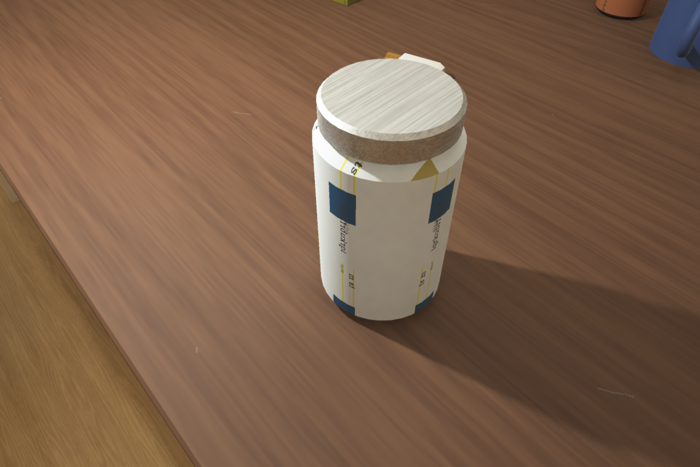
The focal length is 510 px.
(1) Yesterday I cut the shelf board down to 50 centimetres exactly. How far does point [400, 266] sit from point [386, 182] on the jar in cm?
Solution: 5.3 centimetres
